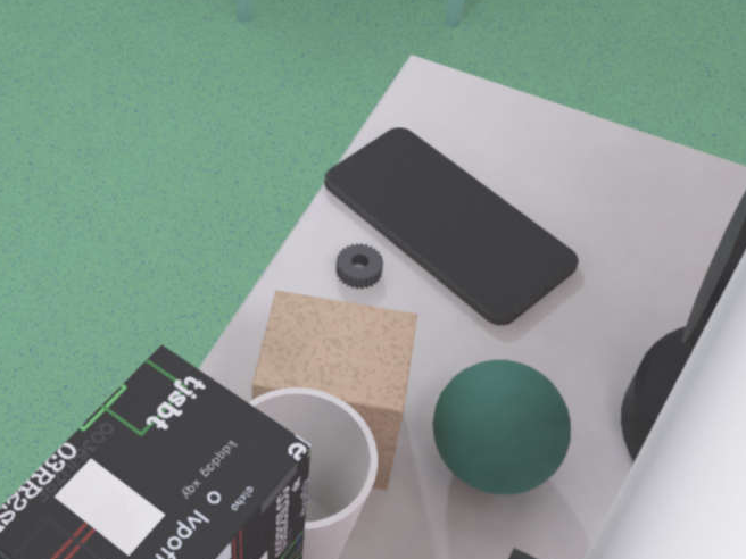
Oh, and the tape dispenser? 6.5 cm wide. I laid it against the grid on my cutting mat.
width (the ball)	6.4 cm.
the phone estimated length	15.2 cm.
